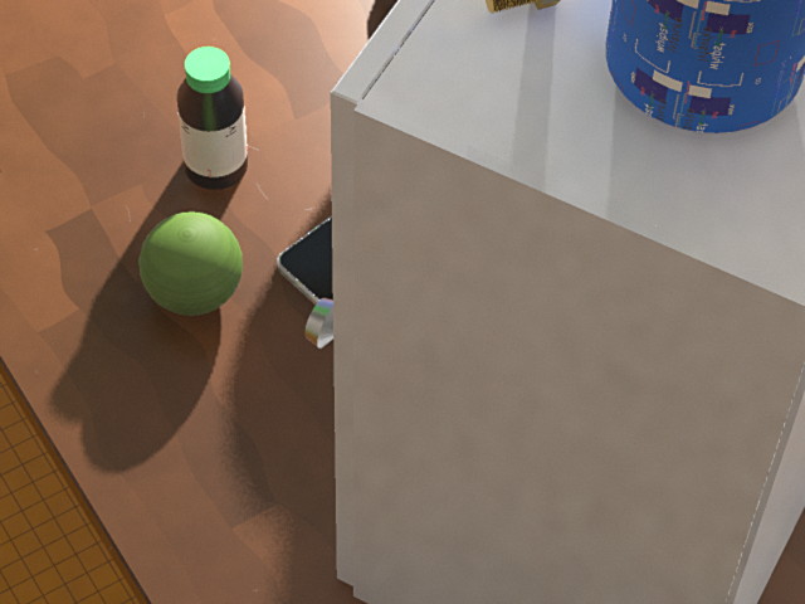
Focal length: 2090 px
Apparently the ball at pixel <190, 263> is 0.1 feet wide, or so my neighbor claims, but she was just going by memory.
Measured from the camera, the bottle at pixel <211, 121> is 4.7 feet away.
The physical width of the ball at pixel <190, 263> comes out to 0.2 feet.
